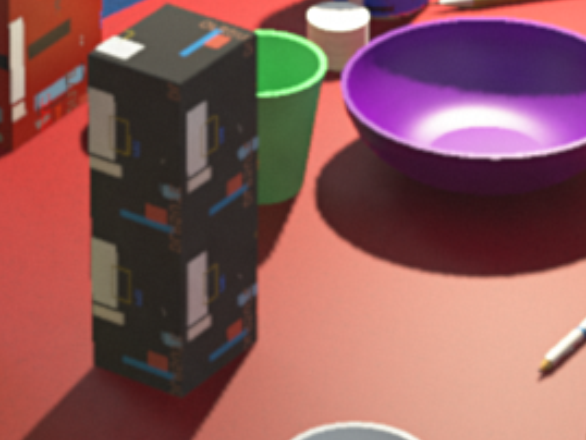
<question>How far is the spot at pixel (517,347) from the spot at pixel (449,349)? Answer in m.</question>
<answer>Estimated: 0.04 m.</answer>
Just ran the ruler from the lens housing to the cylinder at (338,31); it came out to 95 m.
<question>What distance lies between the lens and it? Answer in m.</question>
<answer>It looks closer to 2.98 m, so I'd double-check that 95 m.</answer>
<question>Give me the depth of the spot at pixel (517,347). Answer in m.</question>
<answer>The spot at pixel (517,347) sits about 2.71 m away.</answer>
